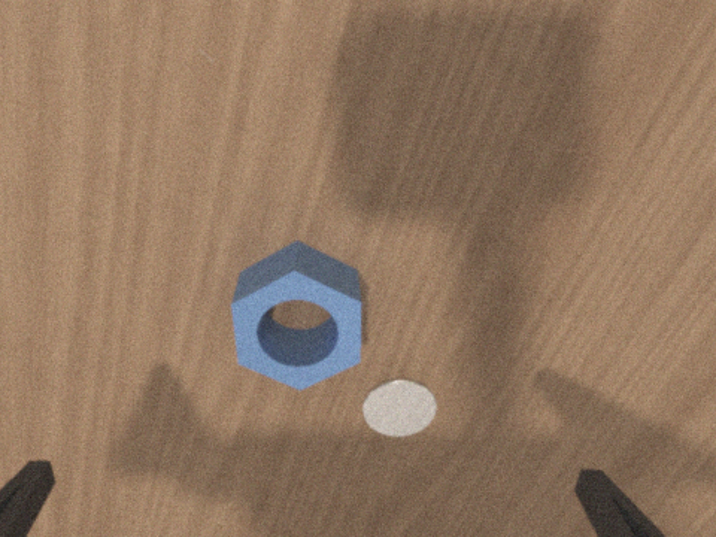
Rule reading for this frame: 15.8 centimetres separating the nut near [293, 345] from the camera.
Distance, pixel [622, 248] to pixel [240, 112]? 11 centimetres
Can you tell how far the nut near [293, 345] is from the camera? 15.8 centimetres
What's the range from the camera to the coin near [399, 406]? 18 centimetres
